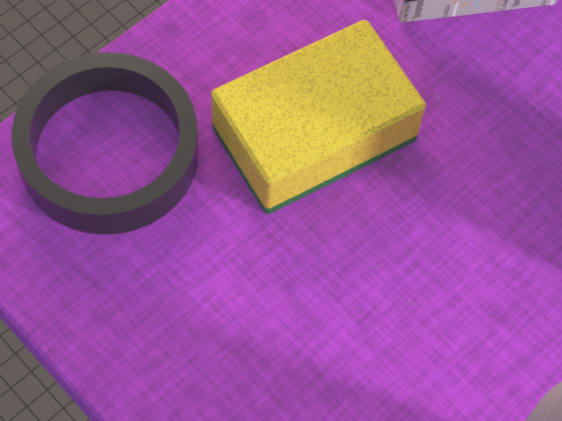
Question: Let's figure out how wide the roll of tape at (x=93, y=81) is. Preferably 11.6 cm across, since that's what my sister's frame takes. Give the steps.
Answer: Distance from the camera ≈ 66.0 cm
Endpoints: (16, 163), (195, 123)
Apparent span = √((195 − 16)² + (163 − 123)²) = 183 px
Focal length ≈ 1300 px
Real span = distance from the camera × apparent span / focal length = 66.0 × 183 / 1300 = 9.3 cm
